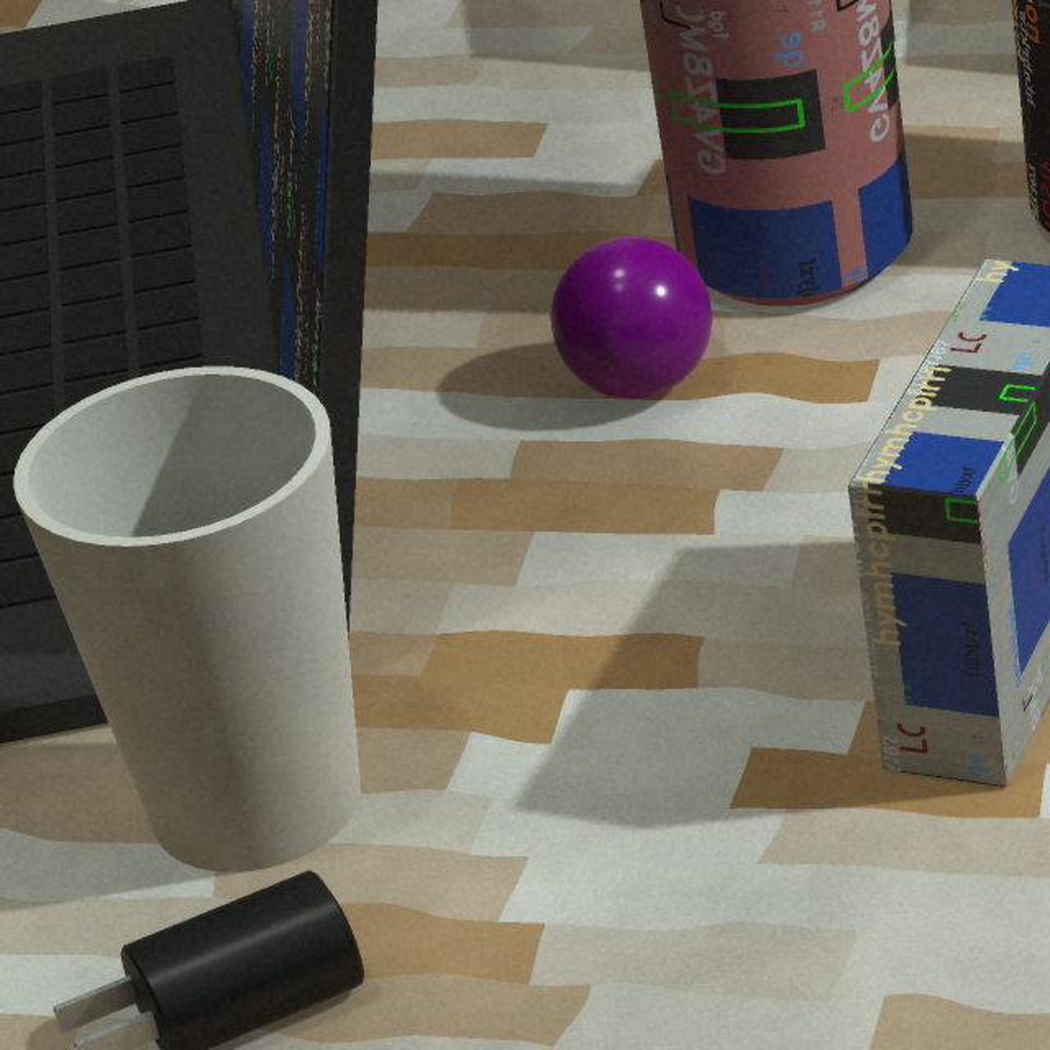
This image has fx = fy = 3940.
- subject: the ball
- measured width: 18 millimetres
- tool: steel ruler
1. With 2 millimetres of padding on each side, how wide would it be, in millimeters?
22 millimetres
